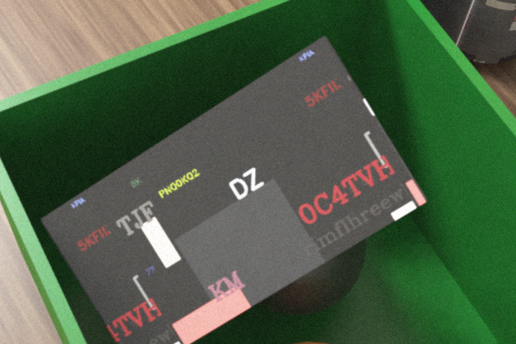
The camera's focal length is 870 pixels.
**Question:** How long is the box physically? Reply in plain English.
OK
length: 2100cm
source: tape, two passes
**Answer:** I think there's been a mix-up: it looks like 12.7cm, not 2100cm.

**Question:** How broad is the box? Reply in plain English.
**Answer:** It measures about 7cm.

